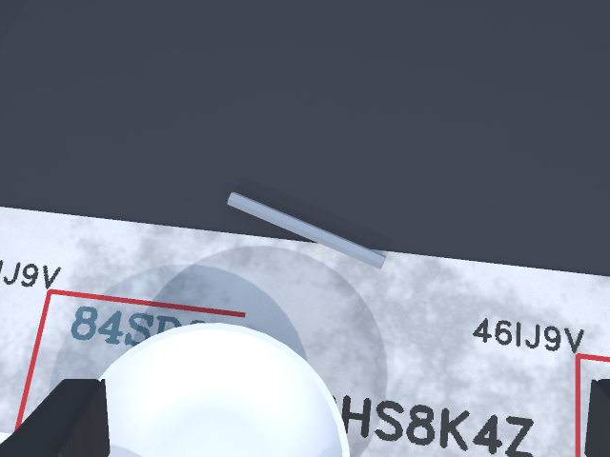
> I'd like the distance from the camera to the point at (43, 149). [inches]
~14.8 inches
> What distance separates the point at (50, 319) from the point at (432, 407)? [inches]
~7.3 inches
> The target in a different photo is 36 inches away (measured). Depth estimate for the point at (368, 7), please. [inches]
~16 inches
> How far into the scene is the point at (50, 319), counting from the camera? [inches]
~13.7 inches
